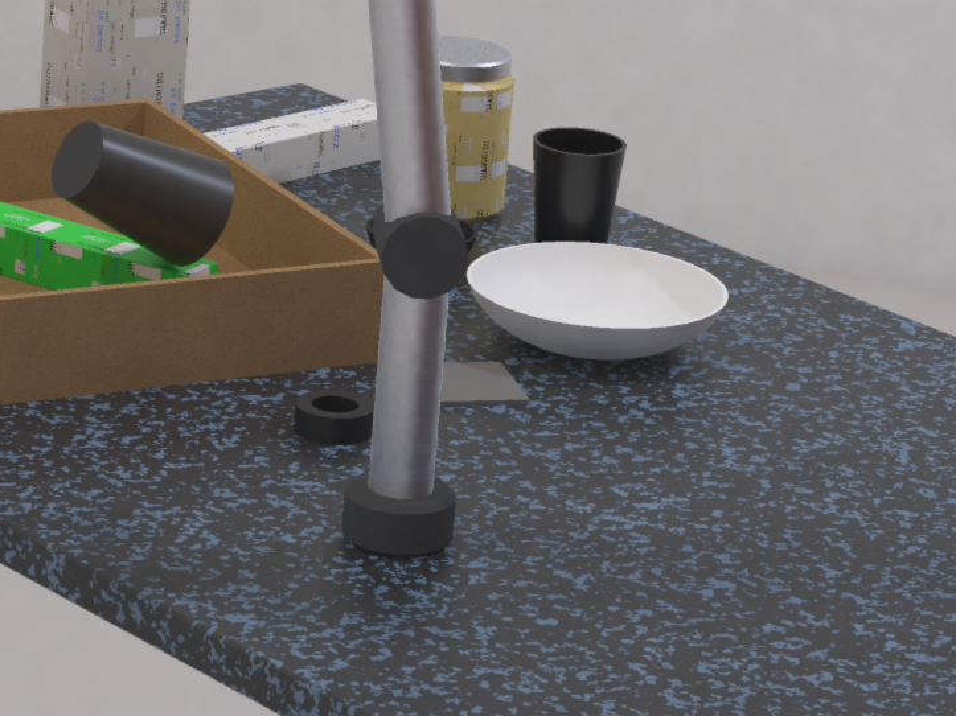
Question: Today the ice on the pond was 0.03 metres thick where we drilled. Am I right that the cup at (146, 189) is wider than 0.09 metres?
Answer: No.

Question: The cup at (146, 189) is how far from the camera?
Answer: 3.01 metres.

